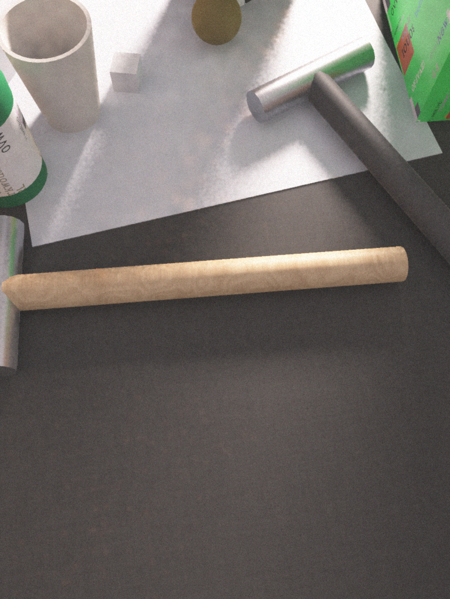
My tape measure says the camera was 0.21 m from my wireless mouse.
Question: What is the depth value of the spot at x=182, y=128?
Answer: About 0.46 m.

